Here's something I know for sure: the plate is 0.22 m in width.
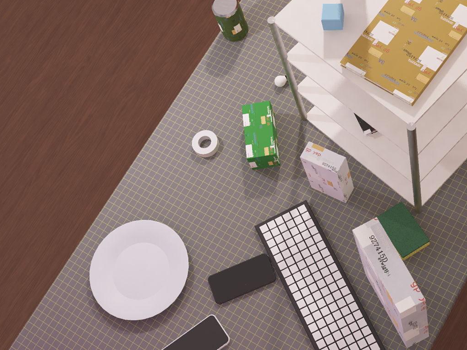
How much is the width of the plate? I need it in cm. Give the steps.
Real size ≈ 22.0 cm (from the question)
So the width is 22.0 cm.
